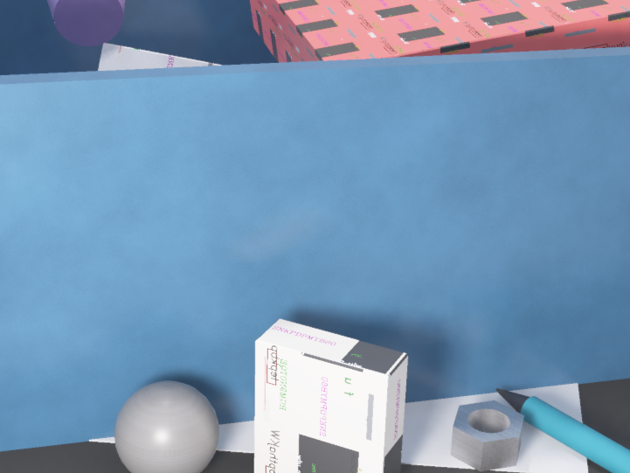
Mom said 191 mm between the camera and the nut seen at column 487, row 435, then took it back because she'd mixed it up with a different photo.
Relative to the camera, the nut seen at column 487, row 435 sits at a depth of 801 mm.
